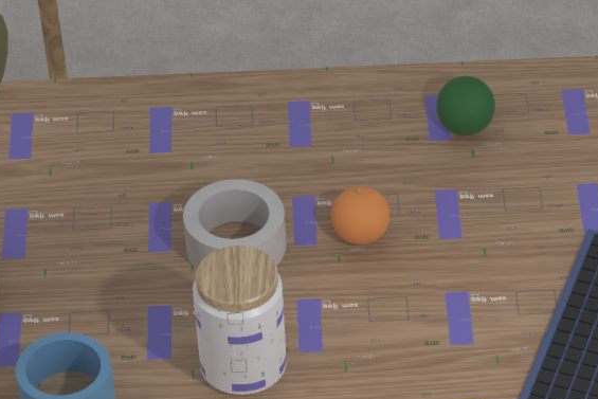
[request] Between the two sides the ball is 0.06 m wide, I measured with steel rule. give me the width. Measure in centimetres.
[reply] 6 cm
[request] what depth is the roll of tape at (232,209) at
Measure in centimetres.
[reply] 241 cm
